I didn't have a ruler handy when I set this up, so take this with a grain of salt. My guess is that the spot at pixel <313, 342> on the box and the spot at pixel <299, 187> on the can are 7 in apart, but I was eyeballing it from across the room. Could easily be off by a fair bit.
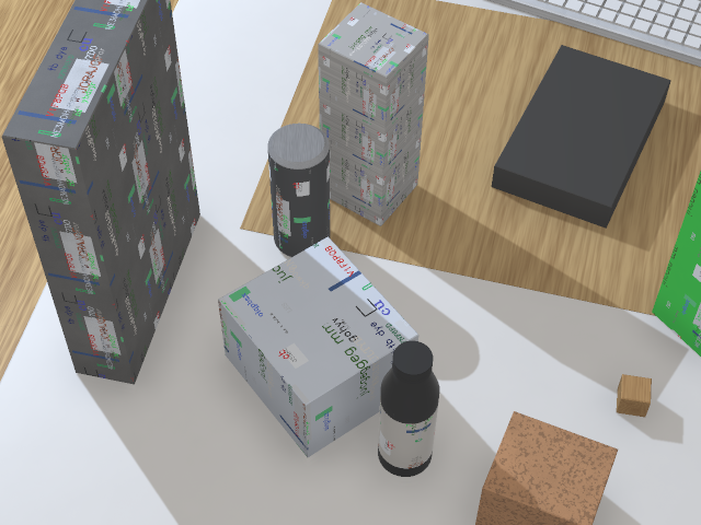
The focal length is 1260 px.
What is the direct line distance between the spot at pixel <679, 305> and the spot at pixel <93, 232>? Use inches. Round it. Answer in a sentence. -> They're about 20 in apart.
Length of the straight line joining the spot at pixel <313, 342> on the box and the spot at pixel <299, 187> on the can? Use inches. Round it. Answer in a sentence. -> They're about 6 in apart.
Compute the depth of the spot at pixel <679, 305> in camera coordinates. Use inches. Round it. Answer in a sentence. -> It's about 43 in away.
